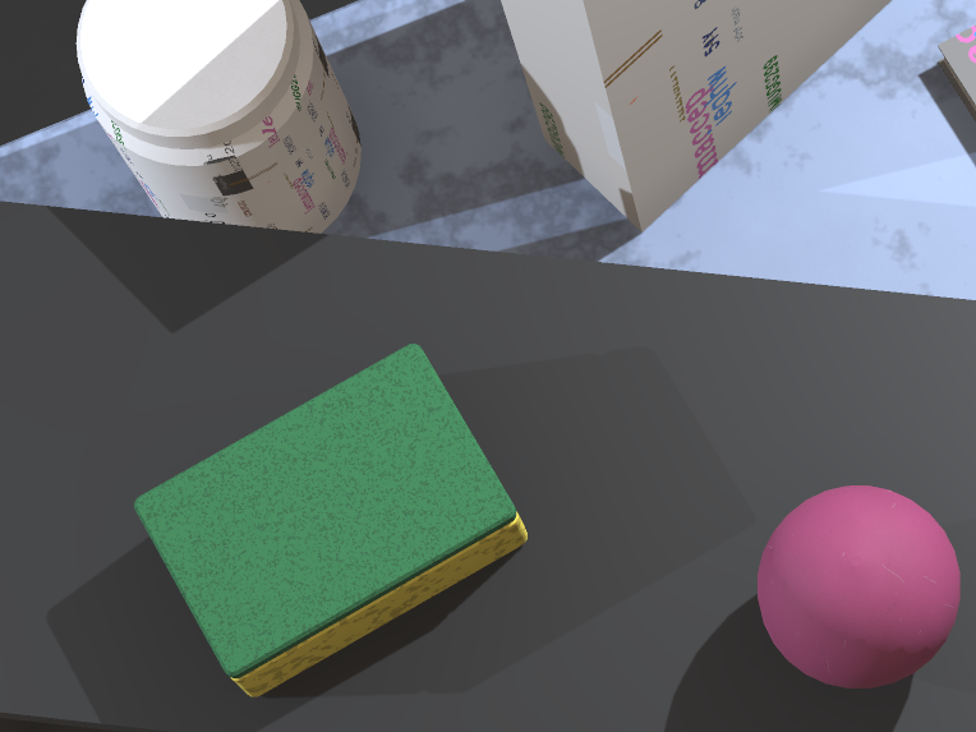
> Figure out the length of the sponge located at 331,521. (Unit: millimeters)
99
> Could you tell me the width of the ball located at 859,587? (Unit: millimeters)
60
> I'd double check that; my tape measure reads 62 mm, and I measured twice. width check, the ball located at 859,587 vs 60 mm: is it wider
Yes
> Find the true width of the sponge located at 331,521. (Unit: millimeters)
73
